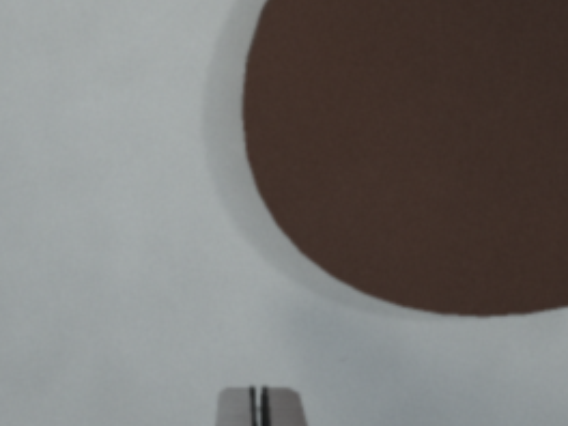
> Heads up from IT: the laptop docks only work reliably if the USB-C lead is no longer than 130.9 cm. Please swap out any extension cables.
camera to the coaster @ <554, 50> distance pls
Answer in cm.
14.6 cm
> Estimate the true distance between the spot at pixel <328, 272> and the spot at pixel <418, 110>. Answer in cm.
3.9 cm
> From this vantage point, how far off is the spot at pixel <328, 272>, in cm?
17.4 cm
